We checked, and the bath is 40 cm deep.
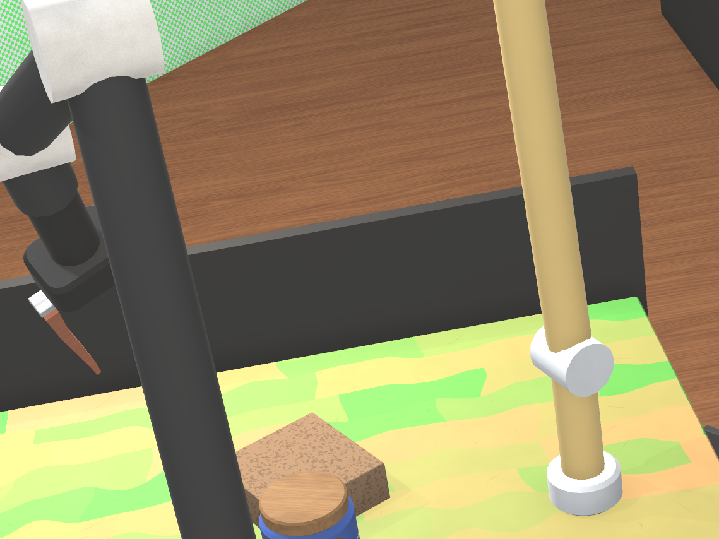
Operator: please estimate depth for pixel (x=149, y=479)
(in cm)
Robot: 183 cm.
